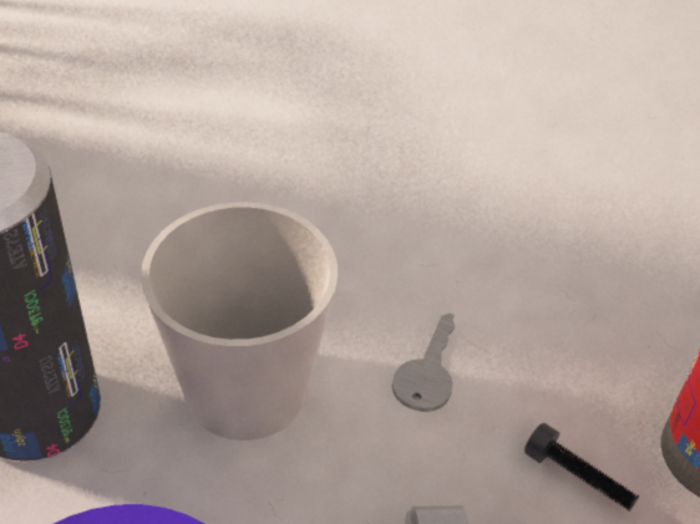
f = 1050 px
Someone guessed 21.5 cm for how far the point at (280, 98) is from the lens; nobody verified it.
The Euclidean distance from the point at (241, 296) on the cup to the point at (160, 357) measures 4.8 cm.
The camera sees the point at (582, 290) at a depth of 49.8 cm.
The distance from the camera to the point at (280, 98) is 58.7 cm.
